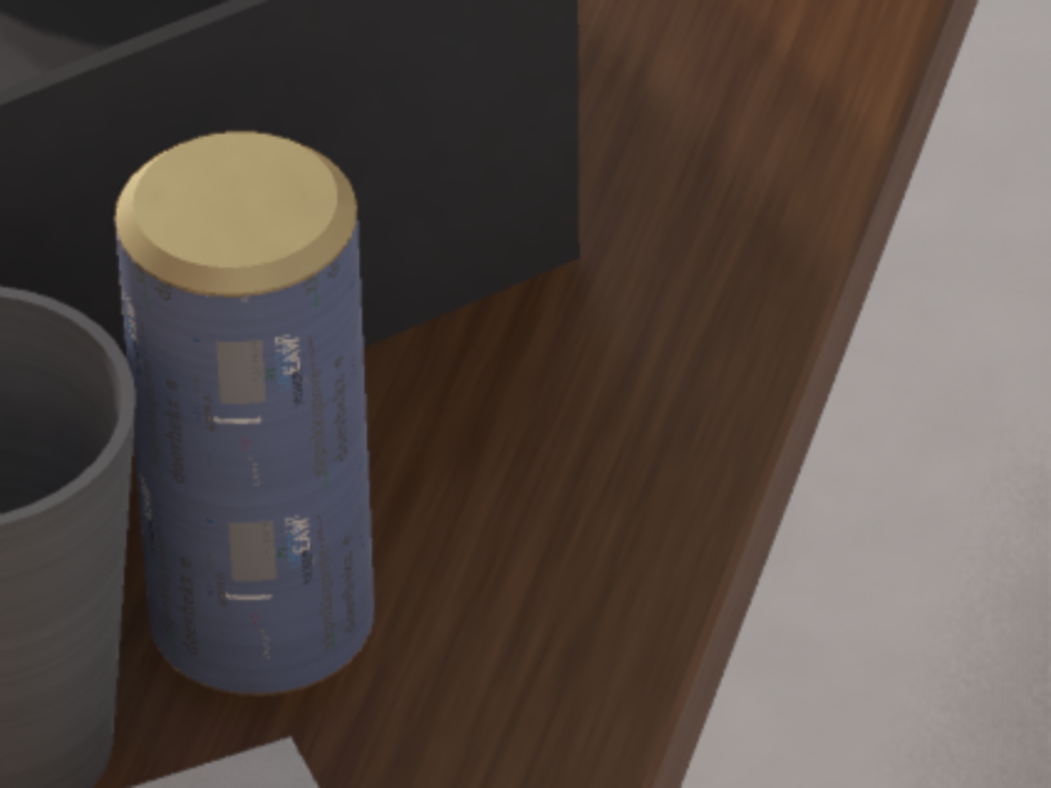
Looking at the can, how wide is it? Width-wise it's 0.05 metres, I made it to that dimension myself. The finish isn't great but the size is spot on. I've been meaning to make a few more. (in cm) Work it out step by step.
Actual span: about 5.0 cm (from the question)
So the width is 5.0 cm.
